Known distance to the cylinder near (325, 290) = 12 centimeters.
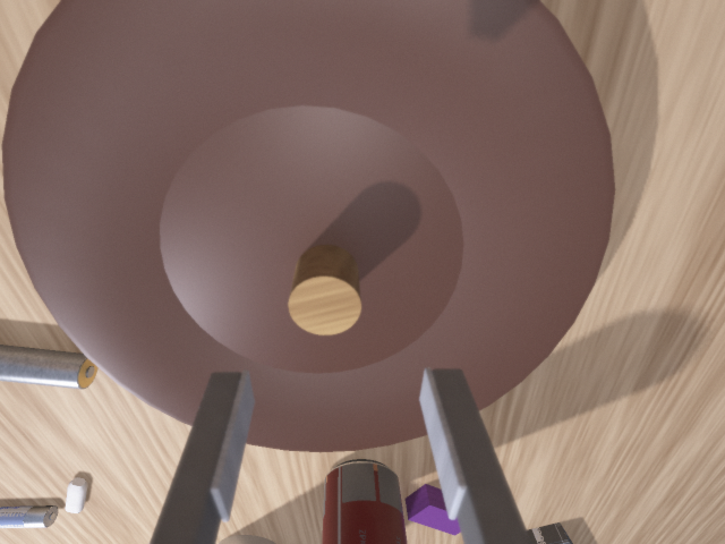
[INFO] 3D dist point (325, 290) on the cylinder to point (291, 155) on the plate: 4.7 centimeters
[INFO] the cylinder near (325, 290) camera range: 12 centimeters
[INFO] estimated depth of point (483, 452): 6 centimeters
